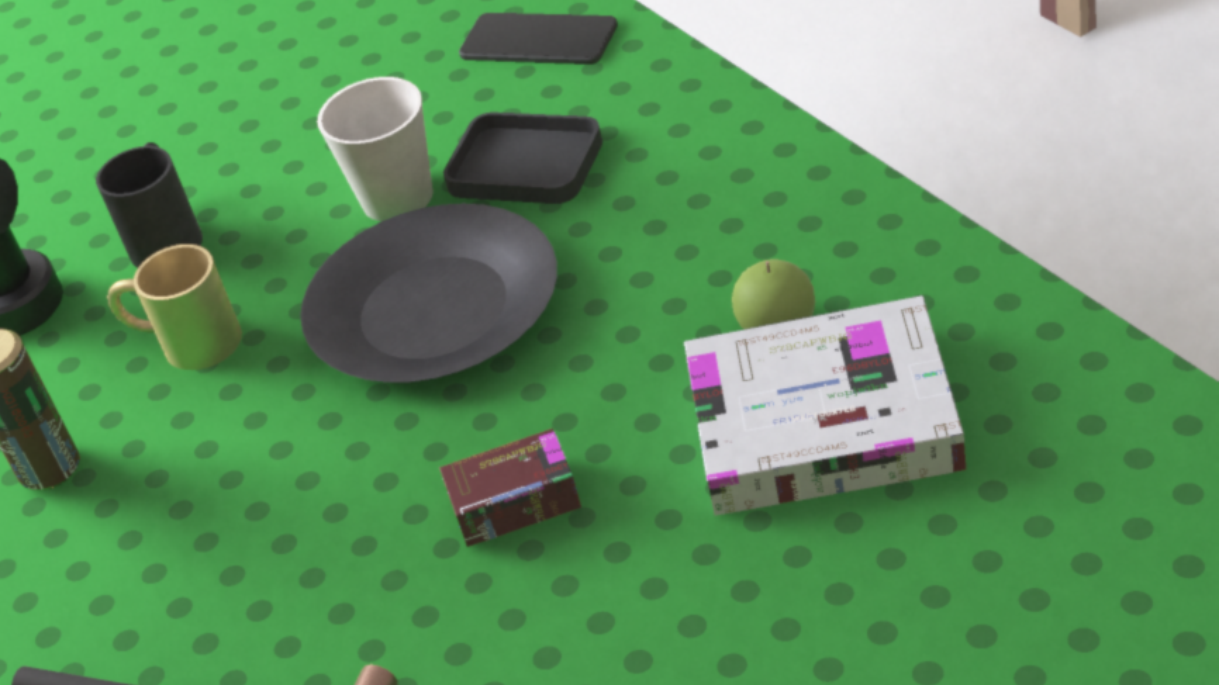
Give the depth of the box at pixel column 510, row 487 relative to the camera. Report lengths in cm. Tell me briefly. Approximately 149 centimeters.
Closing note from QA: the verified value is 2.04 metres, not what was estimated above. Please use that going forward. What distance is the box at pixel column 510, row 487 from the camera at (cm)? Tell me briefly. 204 centimeters.
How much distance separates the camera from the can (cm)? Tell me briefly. It's 217 centimeters away.
